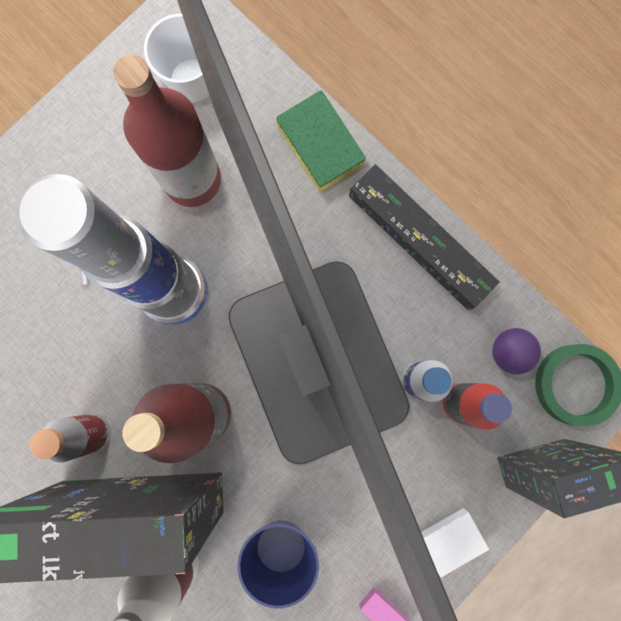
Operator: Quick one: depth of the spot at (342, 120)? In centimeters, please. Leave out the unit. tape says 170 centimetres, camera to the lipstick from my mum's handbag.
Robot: 87.3
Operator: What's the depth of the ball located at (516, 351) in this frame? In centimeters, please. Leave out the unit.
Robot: 78.8
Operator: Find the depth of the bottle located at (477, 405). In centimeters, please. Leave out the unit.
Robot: 70.7
